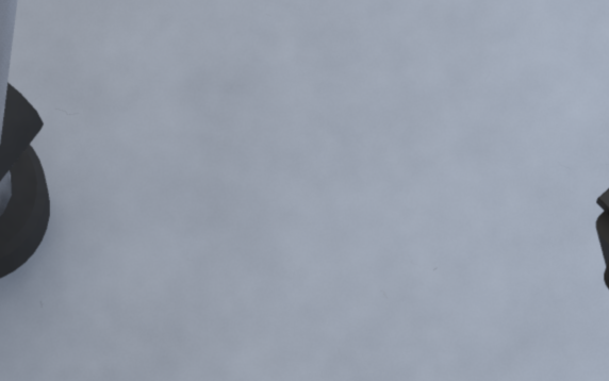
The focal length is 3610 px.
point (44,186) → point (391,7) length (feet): 0.7
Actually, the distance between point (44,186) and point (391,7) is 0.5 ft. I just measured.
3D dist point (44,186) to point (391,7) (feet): 0.5
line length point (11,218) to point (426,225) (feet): 0.5
